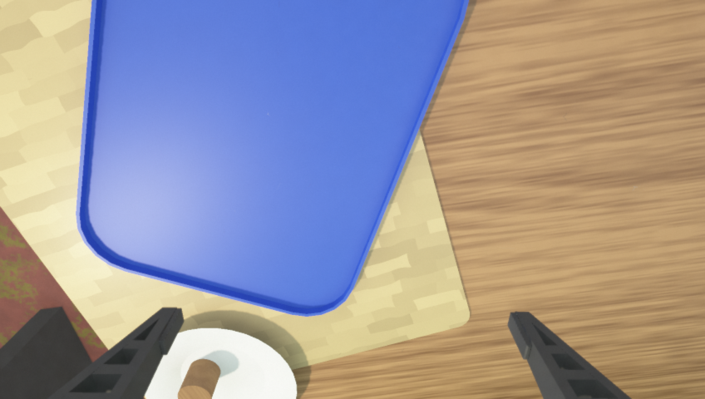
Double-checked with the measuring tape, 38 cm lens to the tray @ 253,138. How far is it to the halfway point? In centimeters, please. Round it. 19 cm
